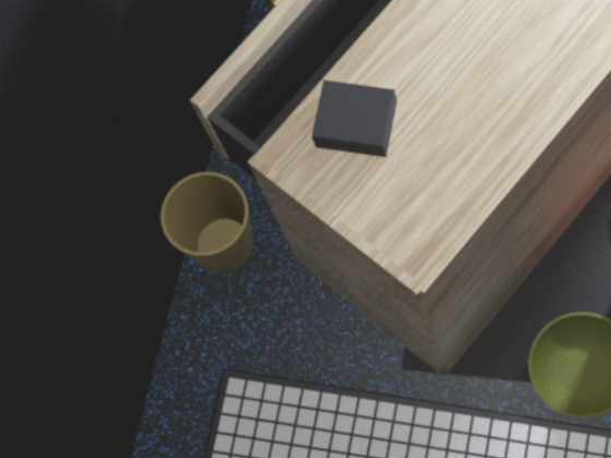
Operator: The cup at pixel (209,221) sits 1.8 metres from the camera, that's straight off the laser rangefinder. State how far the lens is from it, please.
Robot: 1.8 metres
